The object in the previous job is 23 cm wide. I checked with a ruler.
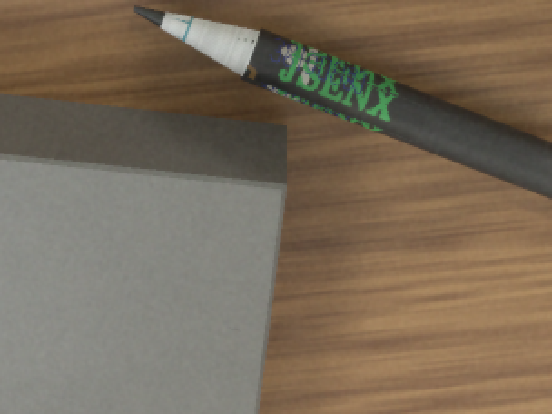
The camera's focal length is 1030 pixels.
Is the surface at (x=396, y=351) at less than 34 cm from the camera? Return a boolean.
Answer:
true
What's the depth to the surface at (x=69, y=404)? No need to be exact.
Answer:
20 cm
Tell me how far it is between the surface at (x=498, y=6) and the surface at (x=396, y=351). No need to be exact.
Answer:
8 cm
